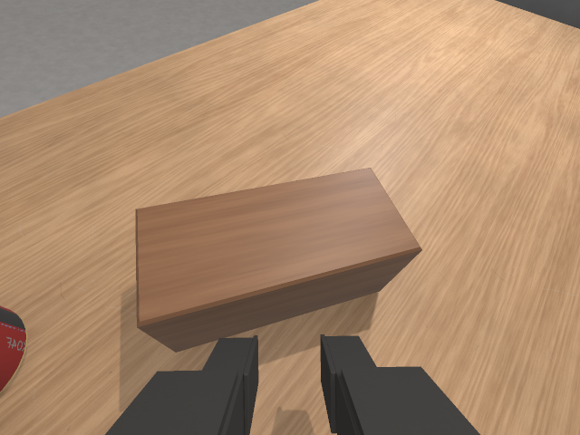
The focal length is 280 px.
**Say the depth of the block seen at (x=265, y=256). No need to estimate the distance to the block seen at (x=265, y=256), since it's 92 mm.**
92 mm

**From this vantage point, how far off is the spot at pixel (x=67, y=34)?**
~1608 mm

